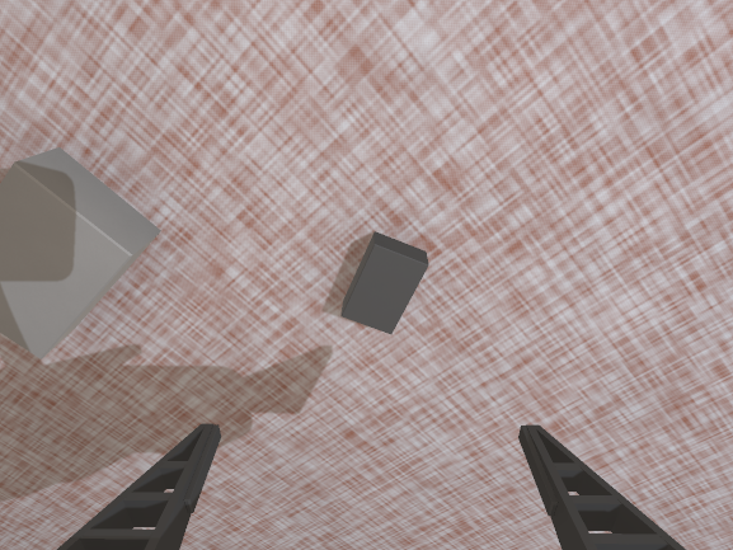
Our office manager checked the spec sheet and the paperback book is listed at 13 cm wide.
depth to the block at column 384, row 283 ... 21 cm
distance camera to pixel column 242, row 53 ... 18 cm
